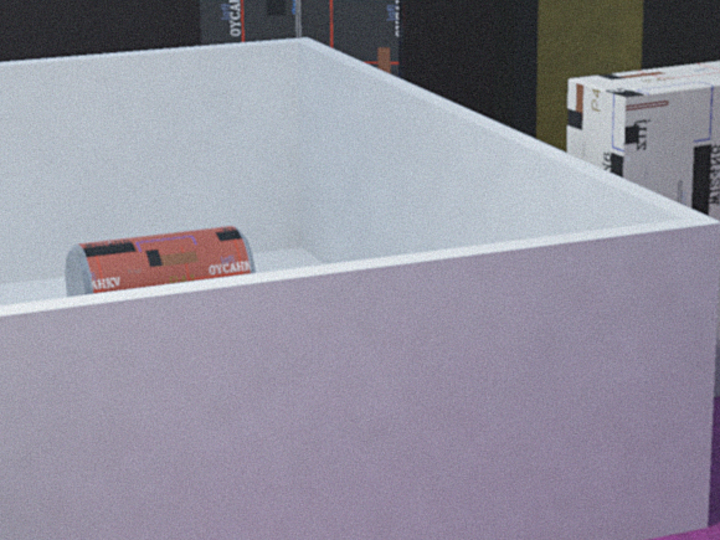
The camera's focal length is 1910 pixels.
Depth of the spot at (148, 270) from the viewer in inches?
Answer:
In camera coordinates, the spot at (148, 270) has a depth of 51.6 inches.
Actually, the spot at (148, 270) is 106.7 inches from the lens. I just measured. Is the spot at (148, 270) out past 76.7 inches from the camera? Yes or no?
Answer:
yes
